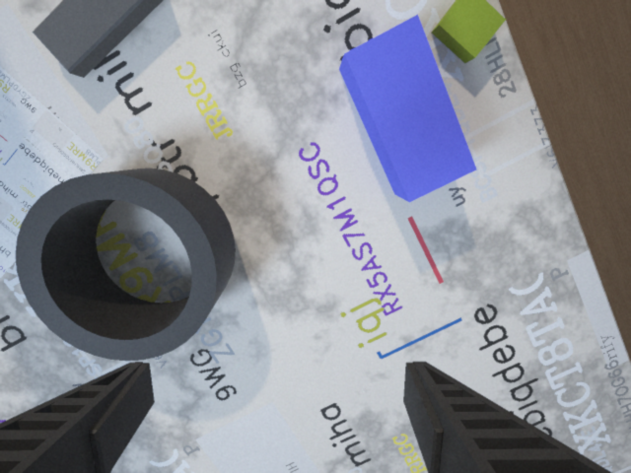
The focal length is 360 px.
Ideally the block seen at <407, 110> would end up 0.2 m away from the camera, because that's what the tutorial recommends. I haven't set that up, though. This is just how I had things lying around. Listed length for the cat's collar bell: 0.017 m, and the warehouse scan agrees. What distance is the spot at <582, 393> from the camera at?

About 0.26 m.

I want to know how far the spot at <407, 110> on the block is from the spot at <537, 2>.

About 1.04 m.

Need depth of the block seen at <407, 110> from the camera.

About 0.18 m.

